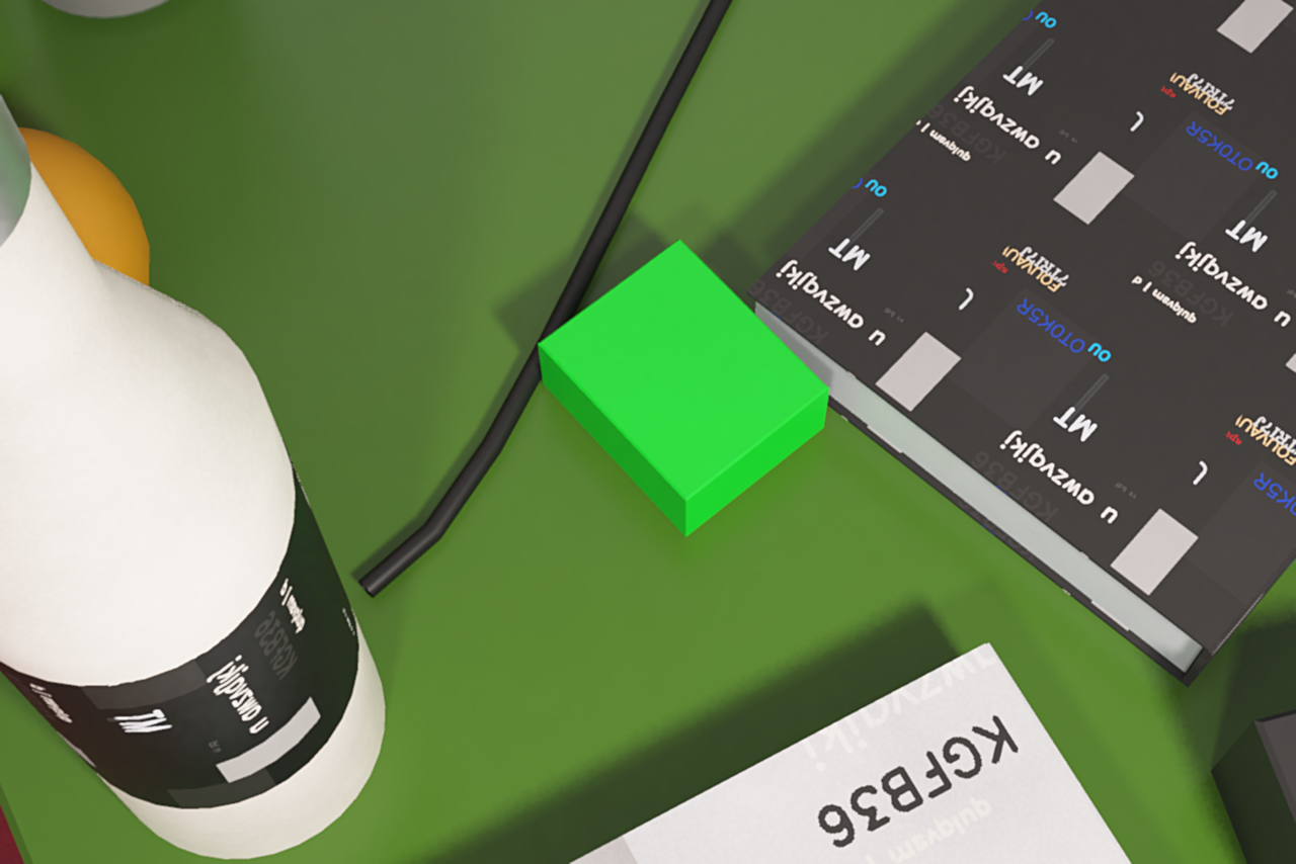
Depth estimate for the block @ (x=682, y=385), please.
44.8 centimetres.
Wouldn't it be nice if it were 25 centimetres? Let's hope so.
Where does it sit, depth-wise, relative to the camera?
44.8 centimetres.
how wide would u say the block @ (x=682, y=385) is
5.4 centimetres.
